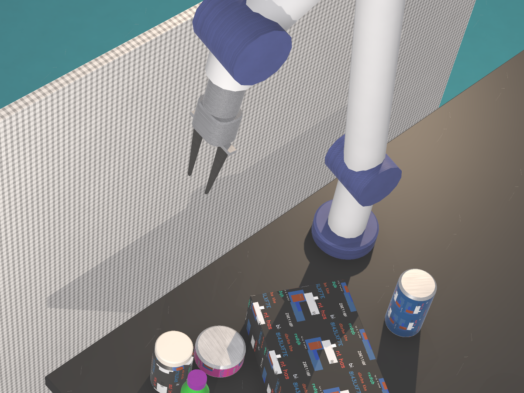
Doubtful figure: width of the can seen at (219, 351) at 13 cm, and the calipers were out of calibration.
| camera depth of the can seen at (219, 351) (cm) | 200 |
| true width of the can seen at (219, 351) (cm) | 8 |
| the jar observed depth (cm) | 189 |
